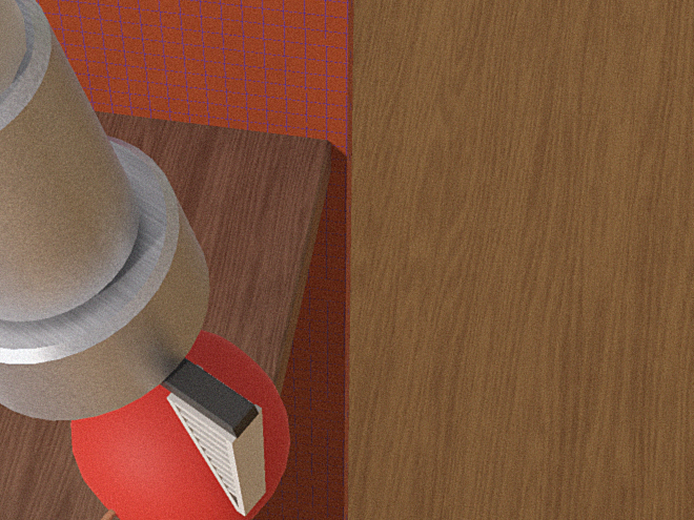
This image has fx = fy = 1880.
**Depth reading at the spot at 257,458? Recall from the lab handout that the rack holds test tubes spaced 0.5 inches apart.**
20.8 inches.

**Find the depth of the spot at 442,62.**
84.5 inches.

